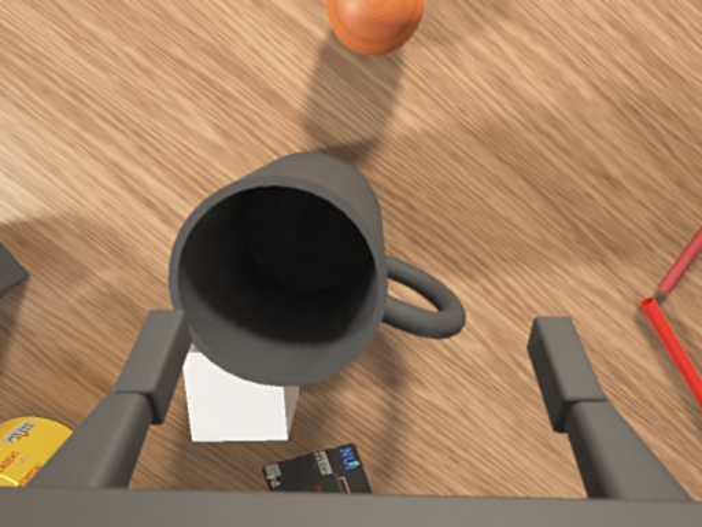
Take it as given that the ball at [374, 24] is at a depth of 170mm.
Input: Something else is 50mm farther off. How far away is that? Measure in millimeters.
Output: That comes to 220mm.
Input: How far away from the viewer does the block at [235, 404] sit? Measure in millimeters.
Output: Relative to the camera, the block at [235, 404] sits at a depth of 199mm.
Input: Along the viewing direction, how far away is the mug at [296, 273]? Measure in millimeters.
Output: The depth of the mug at [296, 273] is 218mm.
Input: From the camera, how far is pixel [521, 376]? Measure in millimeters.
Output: The scene depth at pixel [521, 376] is 229mm.
